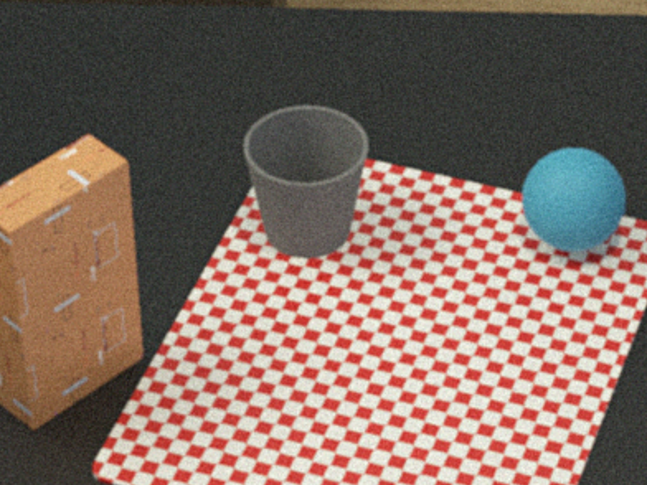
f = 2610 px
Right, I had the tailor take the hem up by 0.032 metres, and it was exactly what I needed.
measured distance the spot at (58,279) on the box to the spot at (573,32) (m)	0.5
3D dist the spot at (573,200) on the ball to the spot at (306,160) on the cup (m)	0.2
